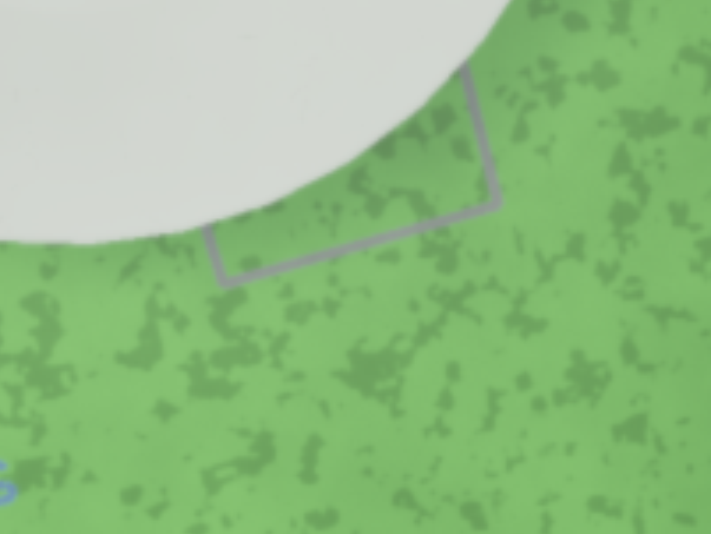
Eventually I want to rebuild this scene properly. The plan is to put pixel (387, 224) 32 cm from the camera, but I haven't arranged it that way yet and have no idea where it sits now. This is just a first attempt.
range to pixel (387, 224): 35.3 cm
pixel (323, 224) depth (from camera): 35.1 cm
